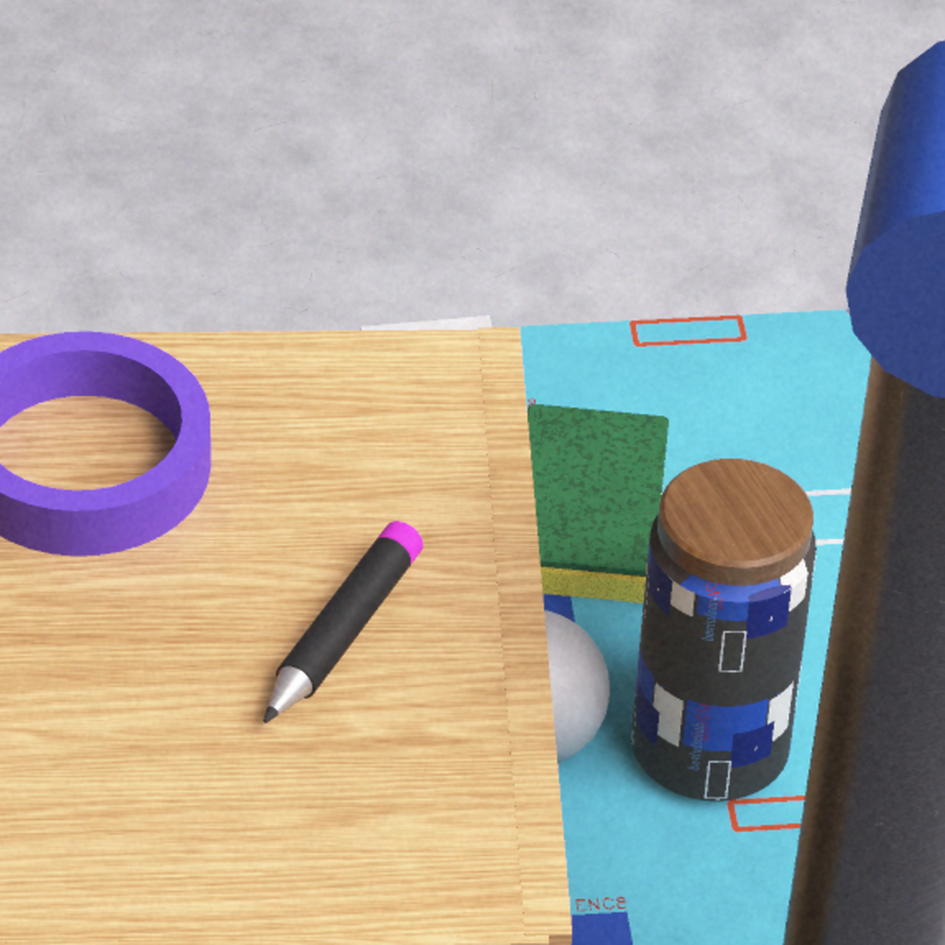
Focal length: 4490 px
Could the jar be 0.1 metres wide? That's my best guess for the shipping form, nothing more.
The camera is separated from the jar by 1.92 metres.
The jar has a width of 0.07 metres.
